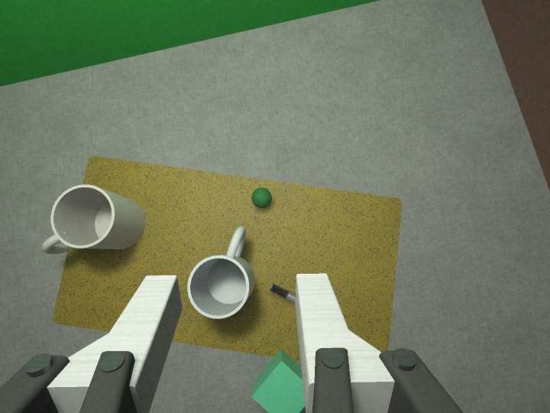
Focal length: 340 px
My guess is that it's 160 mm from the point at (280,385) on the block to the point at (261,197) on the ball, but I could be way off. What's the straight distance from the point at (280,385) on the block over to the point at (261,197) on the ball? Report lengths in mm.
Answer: The distance is about 219 mm.
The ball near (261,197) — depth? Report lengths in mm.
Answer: Somewhere near 432 mm.
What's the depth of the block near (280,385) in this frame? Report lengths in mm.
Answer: Somewhere near 378 mm.
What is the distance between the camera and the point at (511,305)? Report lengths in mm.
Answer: It's 437 mm away.
